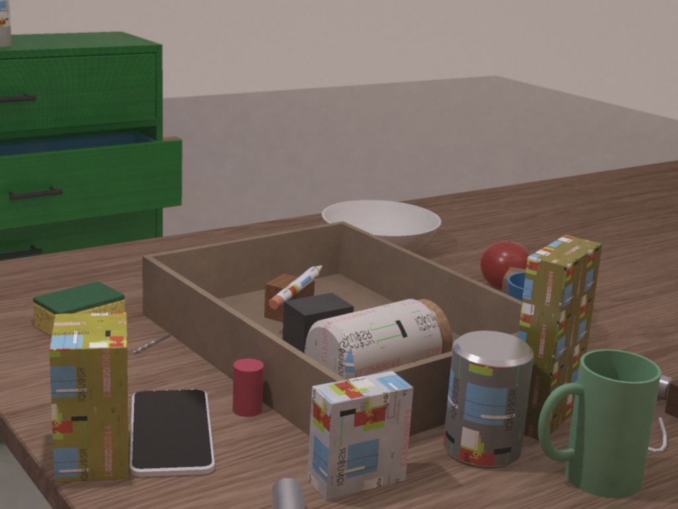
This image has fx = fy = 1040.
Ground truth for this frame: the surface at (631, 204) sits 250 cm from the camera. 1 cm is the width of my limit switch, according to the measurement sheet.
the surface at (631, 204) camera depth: 250 cm
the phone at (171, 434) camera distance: 132 cm
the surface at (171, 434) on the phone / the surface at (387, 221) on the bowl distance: 93 cm
